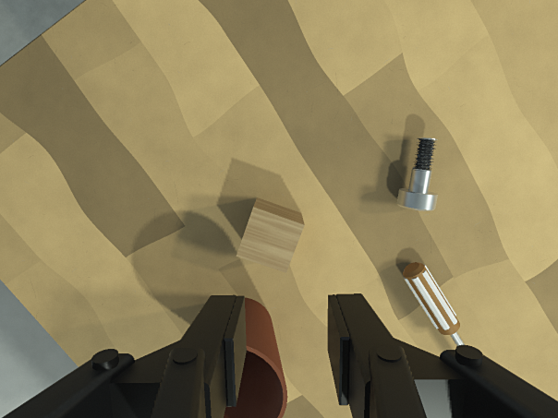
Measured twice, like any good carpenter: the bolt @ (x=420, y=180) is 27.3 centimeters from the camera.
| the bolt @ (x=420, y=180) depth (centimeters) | 27.3 |
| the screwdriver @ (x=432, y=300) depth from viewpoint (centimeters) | 29.7 |
